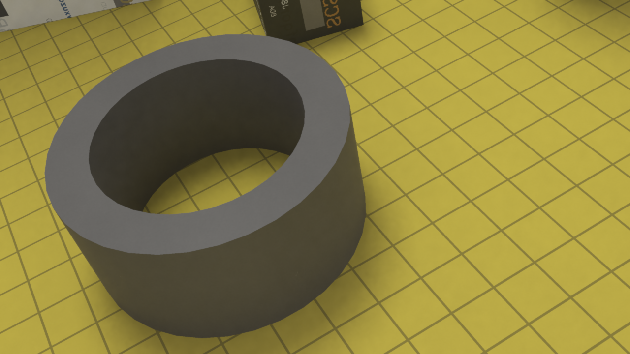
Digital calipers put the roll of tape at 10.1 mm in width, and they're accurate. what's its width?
That 10.1 mm doesn't fit this picture. I'd estimate 10.1 centimeters.
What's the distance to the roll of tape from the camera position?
~21.7 centimeters
